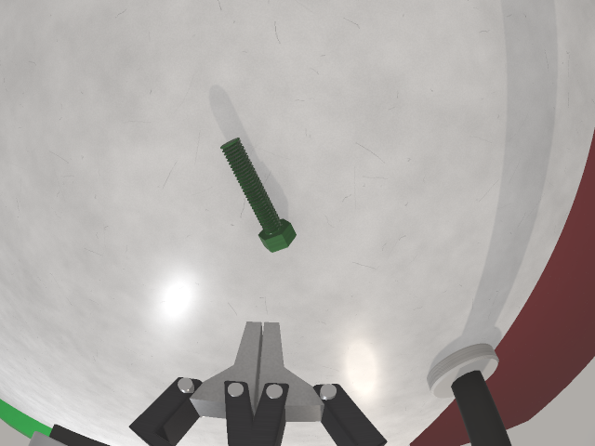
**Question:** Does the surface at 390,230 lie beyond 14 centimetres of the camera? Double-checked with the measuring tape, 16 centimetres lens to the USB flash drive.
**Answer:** yes

